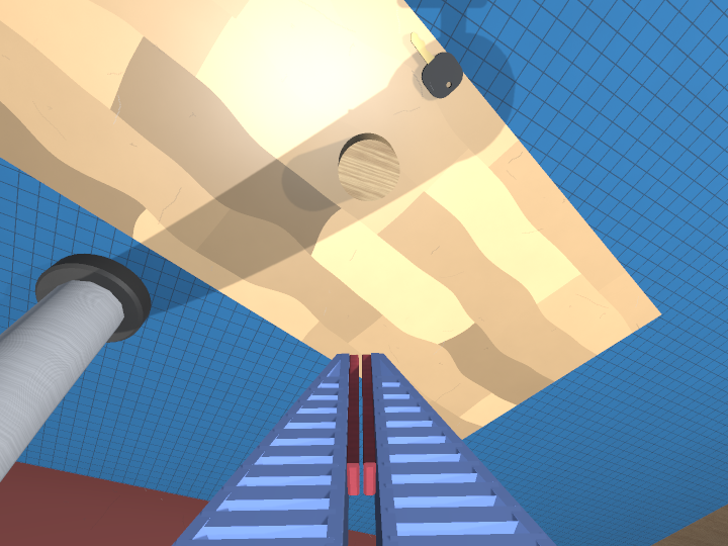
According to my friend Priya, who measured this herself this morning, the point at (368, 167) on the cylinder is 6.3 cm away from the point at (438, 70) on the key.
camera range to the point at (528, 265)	27.1 cm
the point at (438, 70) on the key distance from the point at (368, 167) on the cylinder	6.3 cm
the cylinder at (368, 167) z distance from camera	21 cm
